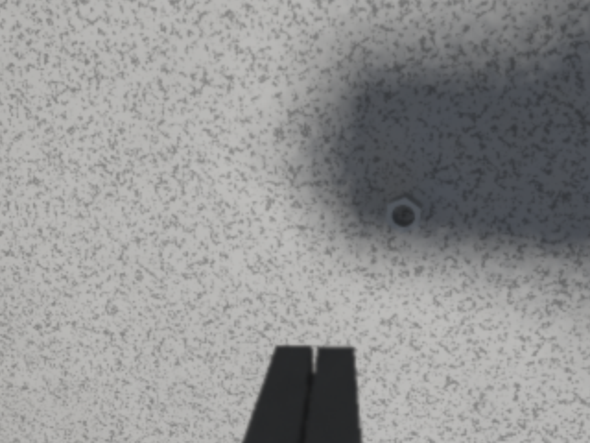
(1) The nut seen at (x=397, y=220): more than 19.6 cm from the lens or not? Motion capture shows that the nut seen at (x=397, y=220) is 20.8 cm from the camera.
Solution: yes
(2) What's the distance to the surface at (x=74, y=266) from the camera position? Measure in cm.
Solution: 27.3
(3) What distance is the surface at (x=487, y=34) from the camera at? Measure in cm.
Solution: 17.7
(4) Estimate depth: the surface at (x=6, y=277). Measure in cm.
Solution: 29
